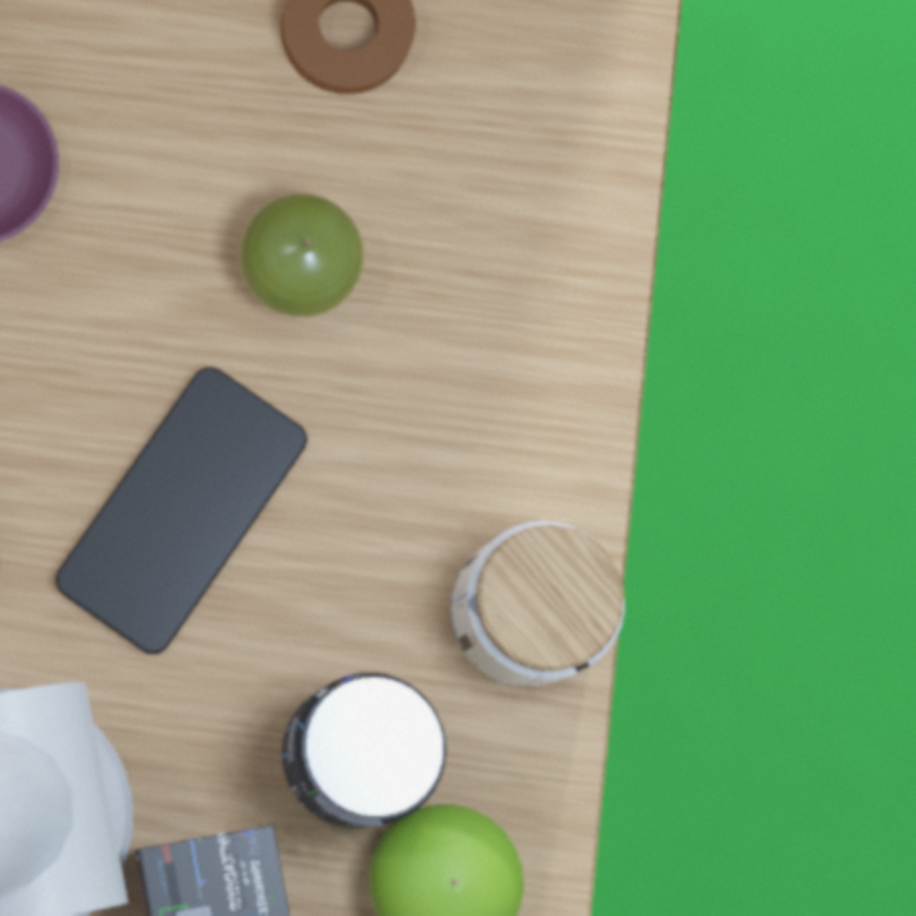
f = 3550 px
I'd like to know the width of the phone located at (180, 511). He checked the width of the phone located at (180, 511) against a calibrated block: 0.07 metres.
0.07 metres
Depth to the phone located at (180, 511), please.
~1.88 metres
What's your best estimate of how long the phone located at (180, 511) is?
~0.15 metres
